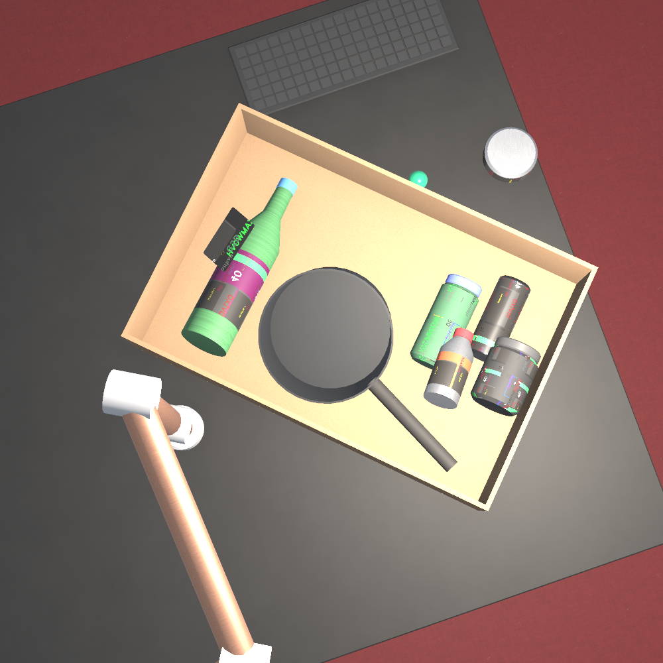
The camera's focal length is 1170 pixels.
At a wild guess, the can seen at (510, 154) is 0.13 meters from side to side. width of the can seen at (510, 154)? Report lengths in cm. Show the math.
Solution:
Depth ~ 186.6 cm
Opposite edges: (486, 143), (533, 166)
Span in pixels = sqrt((533 - 486)**2 + (166 - 143)**2) = 52 px
Real span = depth * span in pixels / focal length = 186.6 * 52 / 1170 = 8.3 cm
